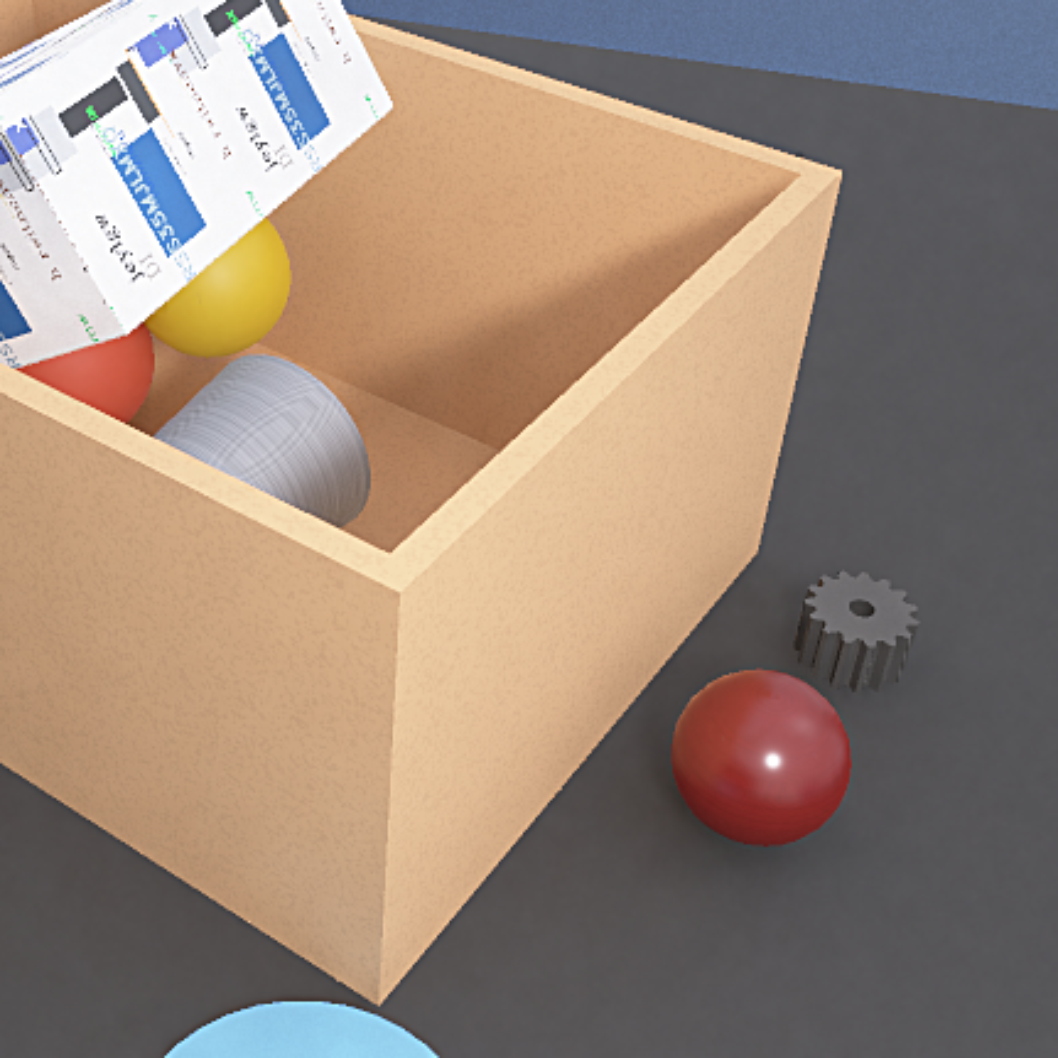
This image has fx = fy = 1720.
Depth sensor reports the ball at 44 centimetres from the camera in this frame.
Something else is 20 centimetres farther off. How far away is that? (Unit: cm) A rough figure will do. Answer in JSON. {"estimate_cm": 64}
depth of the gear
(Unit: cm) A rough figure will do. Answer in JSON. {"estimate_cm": 51}
